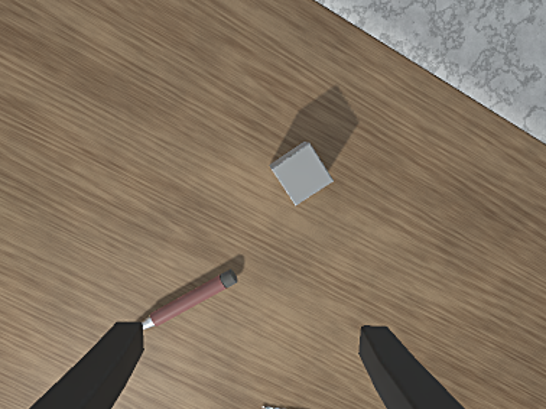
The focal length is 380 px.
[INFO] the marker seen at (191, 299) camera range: 13.5 inches
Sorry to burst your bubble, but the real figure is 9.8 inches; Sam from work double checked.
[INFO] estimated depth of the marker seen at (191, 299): 9.8 inches
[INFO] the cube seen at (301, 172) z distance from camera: 8.7 inches
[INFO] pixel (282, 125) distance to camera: 9.5 inches
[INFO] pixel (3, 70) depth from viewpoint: 8.9 inches
